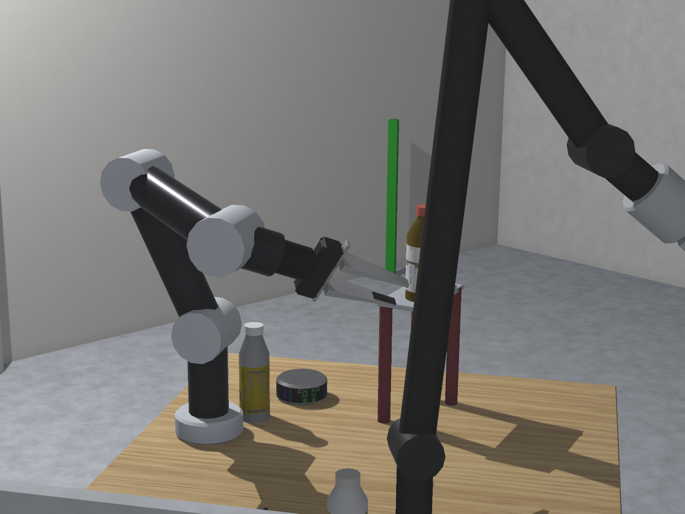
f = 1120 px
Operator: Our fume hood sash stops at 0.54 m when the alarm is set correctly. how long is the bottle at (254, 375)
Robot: 0.16 m.
